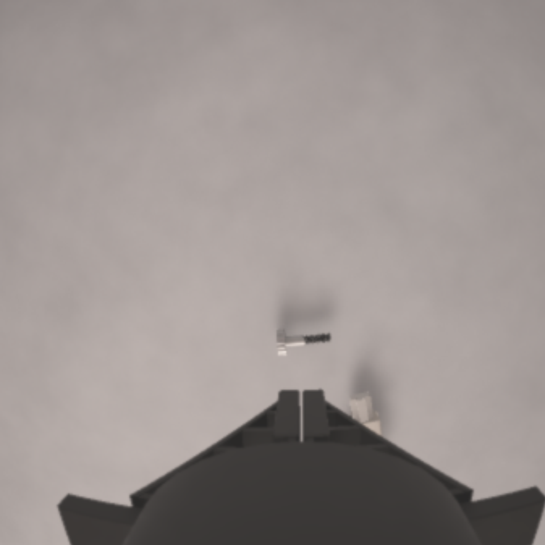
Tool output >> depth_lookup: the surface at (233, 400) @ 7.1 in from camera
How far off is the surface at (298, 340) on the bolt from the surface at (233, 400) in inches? 1.7
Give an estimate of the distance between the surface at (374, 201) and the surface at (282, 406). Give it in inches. 4.2
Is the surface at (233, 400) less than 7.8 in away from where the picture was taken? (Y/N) Y
